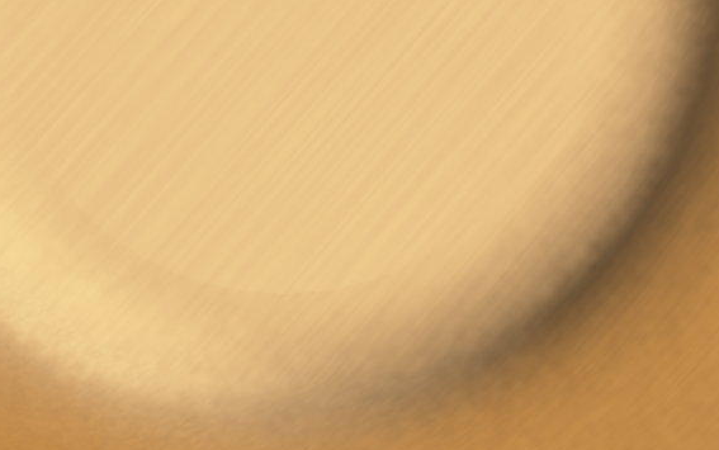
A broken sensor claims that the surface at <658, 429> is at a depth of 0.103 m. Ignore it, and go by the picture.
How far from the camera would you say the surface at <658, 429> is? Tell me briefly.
The surface at <658, 429> sits about 0.358 m away.

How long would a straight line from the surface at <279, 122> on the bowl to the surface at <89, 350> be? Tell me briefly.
About 0.037 m apart.

